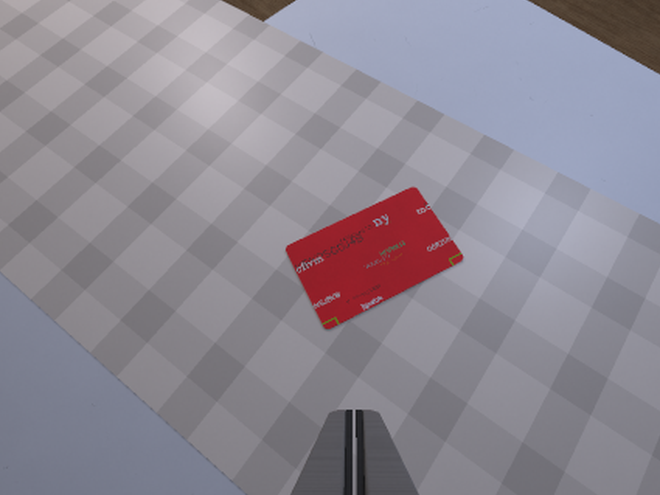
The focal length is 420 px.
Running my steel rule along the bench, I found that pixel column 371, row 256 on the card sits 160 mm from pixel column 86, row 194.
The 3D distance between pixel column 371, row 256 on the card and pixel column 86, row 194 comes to 160 mm.
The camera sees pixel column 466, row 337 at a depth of 188 mm.
